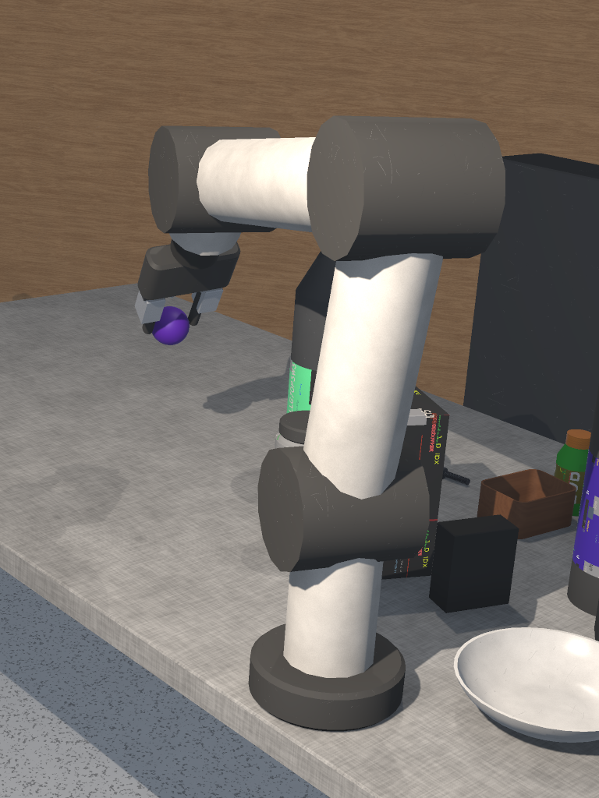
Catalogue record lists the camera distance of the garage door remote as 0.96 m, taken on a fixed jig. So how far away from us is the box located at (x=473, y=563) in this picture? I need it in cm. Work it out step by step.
Actual size ≈ 7.8 cm
Edges: (433, 559), (512, 568)
Apparent size = √((512 - 433)² + (568 - 559)²) = 80 px
Focal length ≈ 1370 px
Depth = focal length × actual size / apparent size = 1370 × 7.8 / 80 = 133.6 cm
